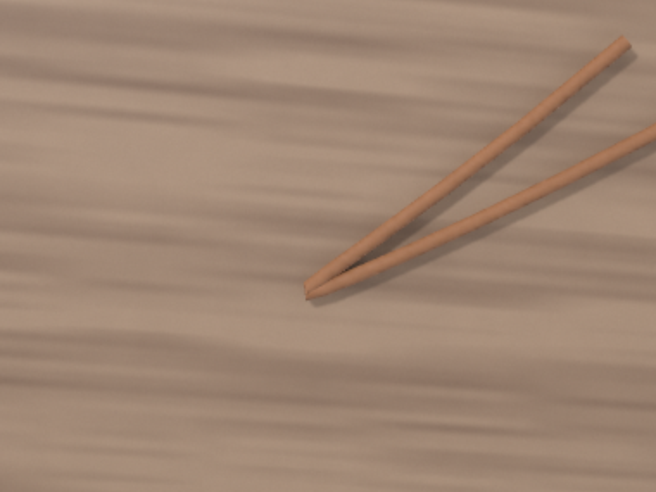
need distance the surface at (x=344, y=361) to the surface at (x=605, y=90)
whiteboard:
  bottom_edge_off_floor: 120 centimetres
About 7.5 centimetres.
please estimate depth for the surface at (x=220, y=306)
About 19.7 centimetres.
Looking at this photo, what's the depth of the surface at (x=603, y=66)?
About 18.1 centimetres.
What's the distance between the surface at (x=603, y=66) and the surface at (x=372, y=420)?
About 8.5 centimetres.
